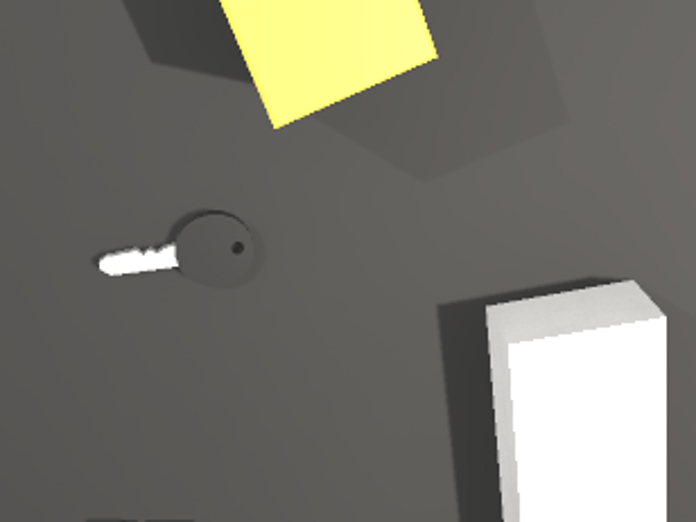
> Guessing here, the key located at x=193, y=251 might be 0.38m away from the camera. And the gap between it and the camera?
0.333m.
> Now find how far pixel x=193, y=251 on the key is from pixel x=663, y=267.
0.141m.
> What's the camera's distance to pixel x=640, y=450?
0.356m.
